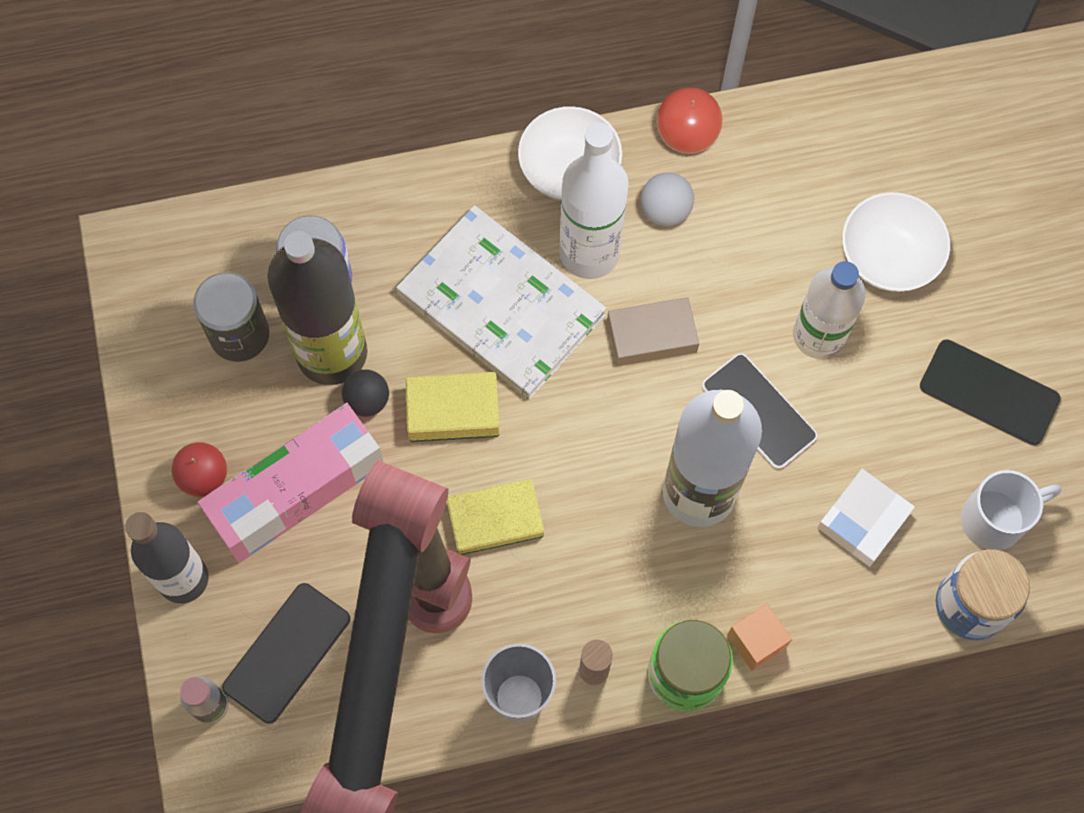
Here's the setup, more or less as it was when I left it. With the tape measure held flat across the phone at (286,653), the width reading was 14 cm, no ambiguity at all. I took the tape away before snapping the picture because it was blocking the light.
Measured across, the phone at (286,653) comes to 14 cm.
